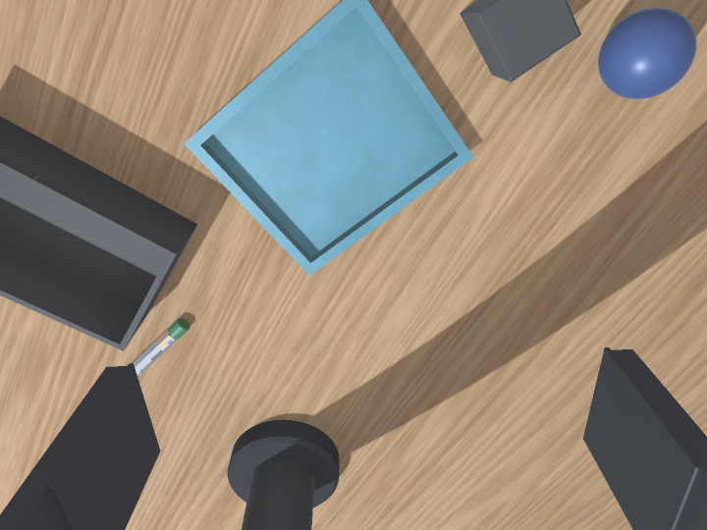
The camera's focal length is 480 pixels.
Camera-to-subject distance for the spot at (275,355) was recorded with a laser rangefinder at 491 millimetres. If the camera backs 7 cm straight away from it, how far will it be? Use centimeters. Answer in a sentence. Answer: That comes to 56.1 cm.
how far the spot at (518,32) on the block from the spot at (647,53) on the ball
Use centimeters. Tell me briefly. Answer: Straight line: 8.6 cm.
